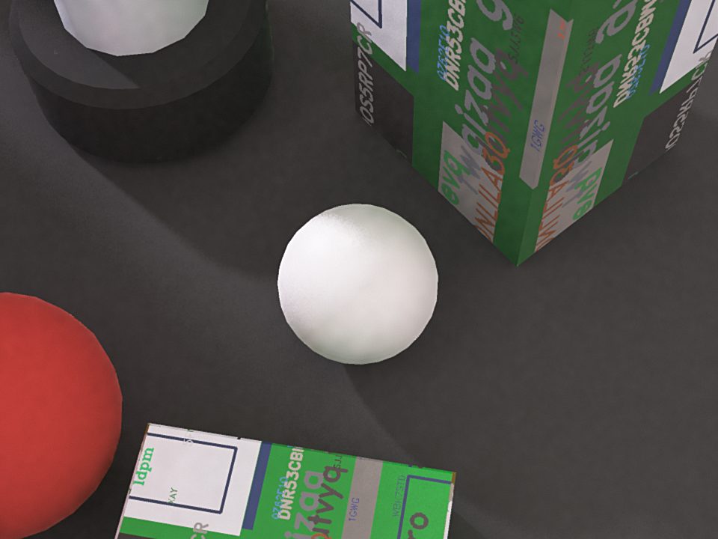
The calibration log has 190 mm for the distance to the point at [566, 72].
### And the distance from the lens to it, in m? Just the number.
0.19

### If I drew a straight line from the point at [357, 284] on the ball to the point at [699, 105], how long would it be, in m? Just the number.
0.113

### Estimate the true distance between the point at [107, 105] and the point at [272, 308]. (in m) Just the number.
0.059

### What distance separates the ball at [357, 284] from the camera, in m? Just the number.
0.211

